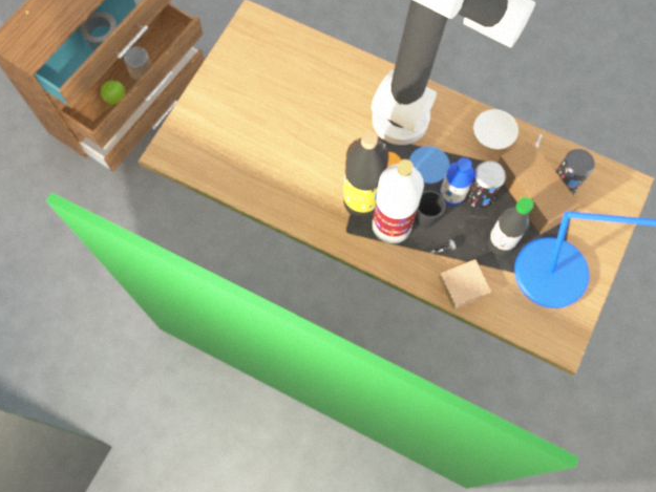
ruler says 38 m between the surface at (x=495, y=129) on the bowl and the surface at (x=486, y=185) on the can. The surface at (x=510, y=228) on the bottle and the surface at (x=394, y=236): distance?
0.26 m
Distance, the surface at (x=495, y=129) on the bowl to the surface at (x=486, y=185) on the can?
That 38 m doesn't fit this picture. I'd estimate 0.24 m.
